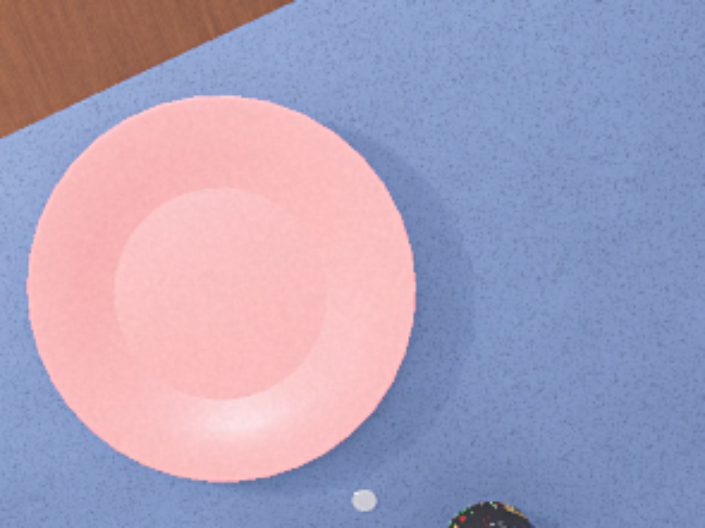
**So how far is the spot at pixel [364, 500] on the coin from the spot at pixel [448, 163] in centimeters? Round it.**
25 centimetres

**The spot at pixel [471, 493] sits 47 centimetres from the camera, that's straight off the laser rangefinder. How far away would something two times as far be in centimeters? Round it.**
94 centimetres

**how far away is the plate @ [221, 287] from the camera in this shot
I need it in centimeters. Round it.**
42 centimetres

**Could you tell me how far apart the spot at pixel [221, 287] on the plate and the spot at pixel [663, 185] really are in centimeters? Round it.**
30 centimetres

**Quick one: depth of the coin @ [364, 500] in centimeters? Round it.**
46 centimetres

